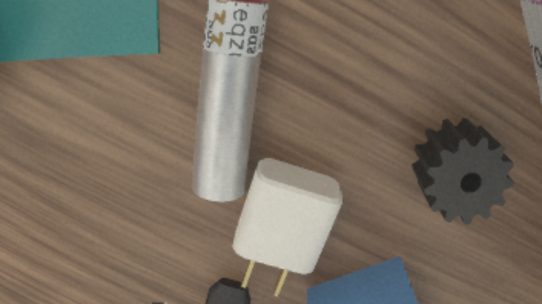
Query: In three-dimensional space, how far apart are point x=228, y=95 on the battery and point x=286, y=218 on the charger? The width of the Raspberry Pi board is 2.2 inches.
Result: 1.8 inches.
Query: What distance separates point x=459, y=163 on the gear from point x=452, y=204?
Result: 0.6 inches.
